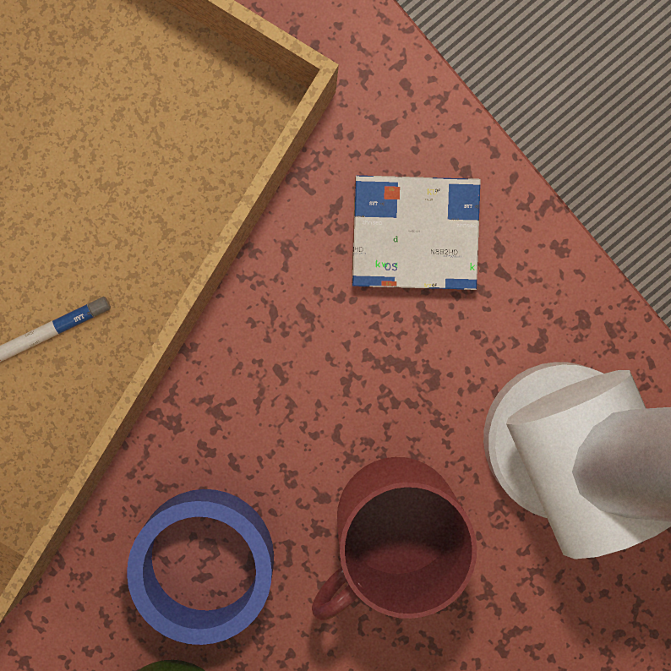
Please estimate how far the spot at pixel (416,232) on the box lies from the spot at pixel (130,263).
I'd say 20 cm.
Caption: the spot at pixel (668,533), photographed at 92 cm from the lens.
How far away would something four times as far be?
That would be 368 cm.
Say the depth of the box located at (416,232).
88.1 cm from the camera.
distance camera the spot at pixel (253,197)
78.4 cm from the camera.
